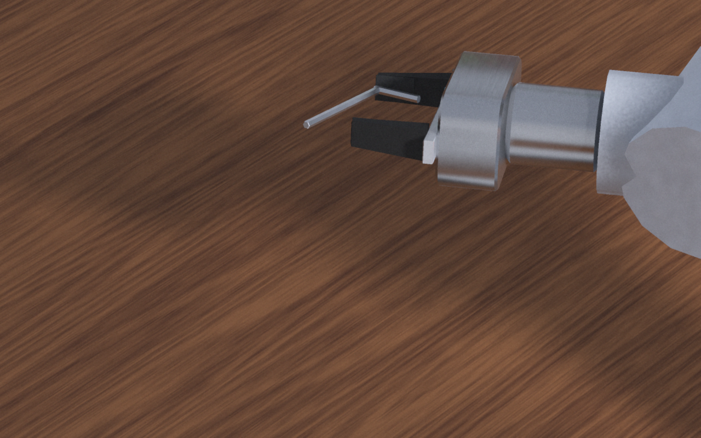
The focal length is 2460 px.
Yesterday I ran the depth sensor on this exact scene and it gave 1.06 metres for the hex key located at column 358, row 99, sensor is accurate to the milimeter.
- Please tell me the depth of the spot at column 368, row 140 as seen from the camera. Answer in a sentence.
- The camera is 1.02 metres from the spot at column 368, row 140.
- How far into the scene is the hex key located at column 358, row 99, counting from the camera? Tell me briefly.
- 1.06 metres, going by the figure you gave.
